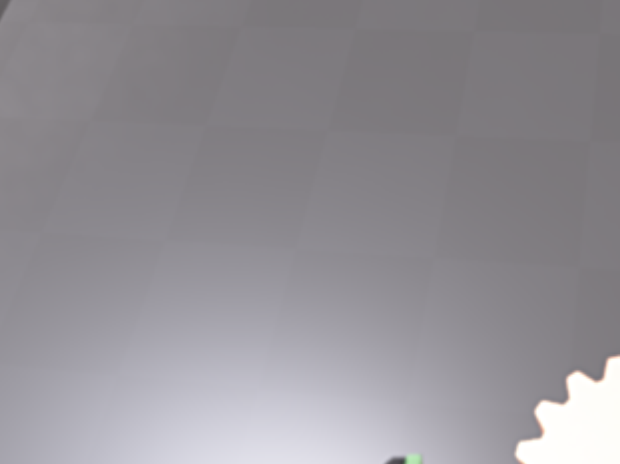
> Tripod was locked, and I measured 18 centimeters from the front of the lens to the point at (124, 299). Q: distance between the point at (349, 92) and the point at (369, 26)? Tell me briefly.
I get 2 centimeters.
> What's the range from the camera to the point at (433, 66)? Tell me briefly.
18.2 centimeters.
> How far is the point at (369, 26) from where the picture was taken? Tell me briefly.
Depth: 19.4 centimeters.
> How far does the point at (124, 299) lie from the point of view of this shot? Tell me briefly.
18 centimeters.
